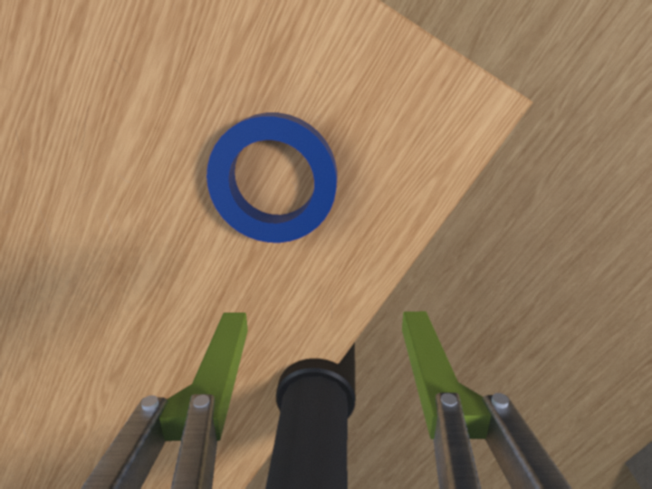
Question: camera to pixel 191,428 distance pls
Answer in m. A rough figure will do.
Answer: ~0.12 meters

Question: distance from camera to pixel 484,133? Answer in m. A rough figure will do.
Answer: ~0.39 meters

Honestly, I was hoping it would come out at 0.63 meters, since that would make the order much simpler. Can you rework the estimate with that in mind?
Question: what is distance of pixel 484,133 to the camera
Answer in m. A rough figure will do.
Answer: ~0.39 meters

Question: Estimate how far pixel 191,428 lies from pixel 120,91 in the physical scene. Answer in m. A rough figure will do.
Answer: ~0.36 meters

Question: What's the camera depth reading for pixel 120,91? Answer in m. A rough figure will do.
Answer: ~0.4 meters

